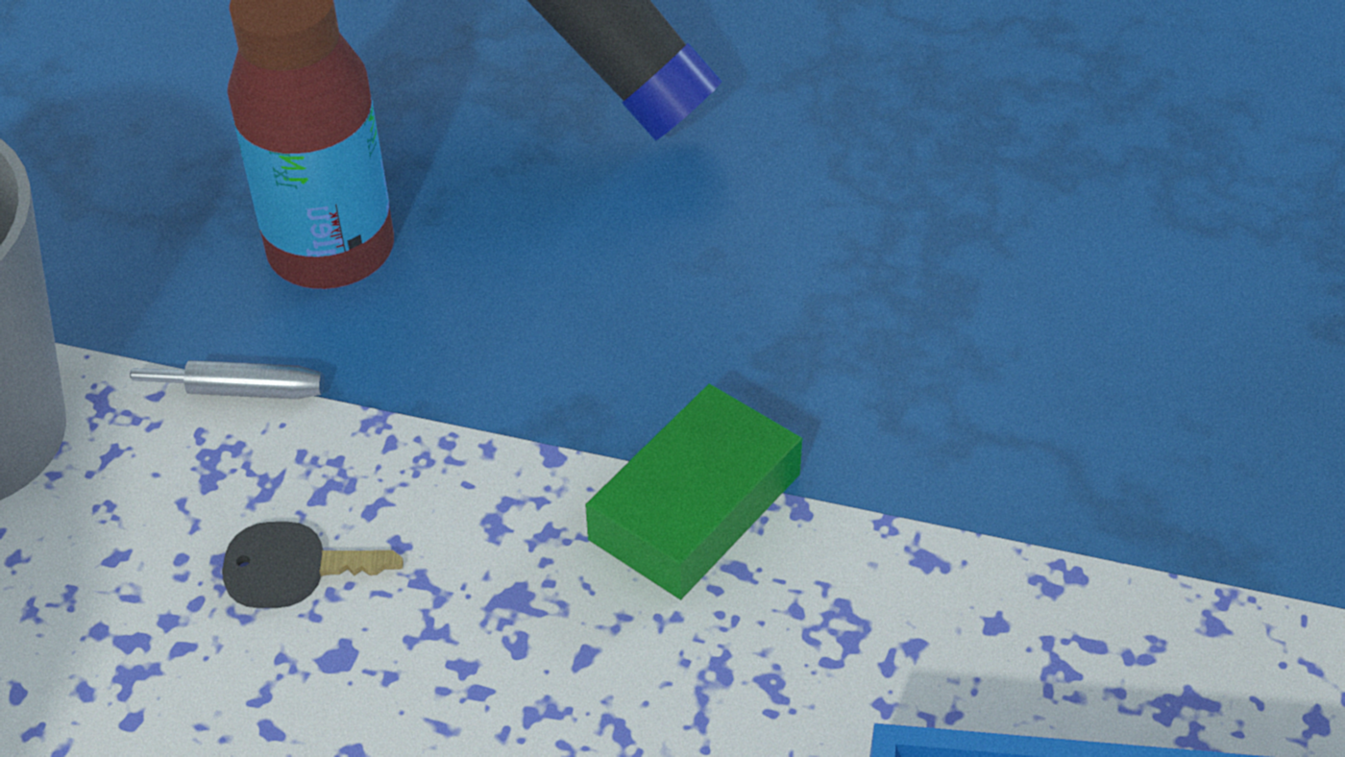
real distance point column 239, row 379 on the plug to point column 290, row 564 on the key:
6.9 centimeters
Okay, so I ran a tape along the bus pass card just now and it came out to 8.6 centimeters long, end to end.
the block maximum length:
5.9 centimeters
